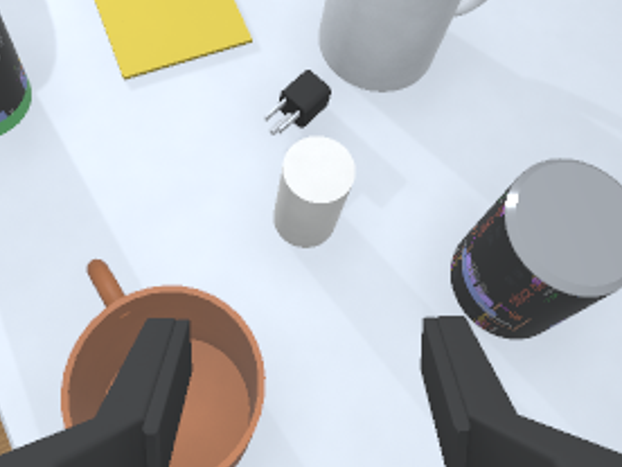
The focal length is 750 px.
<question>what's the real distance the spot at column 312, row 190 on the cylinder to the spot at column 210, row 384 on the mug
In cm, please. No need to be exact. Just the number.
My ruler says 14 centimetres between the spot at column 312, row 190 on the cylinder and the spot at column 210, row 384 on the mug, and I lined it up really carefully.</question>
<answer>14</answer>
